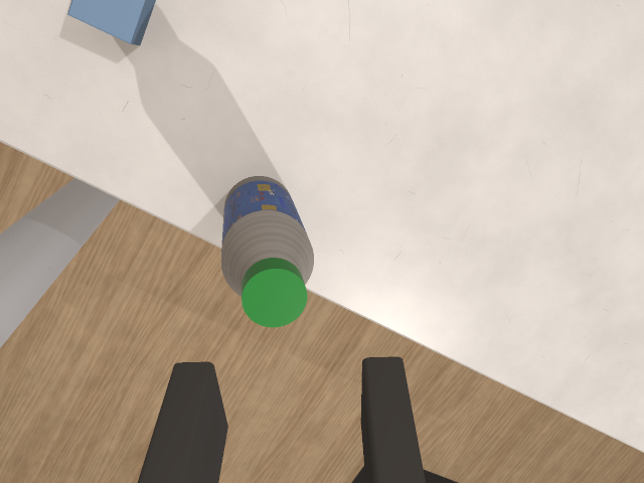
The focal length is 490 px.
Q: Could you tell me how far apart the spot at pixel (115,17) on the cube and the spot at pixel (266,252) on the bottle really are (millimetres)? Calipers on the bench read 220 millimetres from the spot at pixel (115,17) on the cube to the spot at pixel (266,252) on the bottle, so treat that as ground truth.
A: 220
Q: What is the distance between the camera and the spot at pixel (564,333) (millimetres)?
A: 616
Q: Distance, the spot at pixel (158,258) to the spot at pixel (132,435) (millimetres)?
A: 764
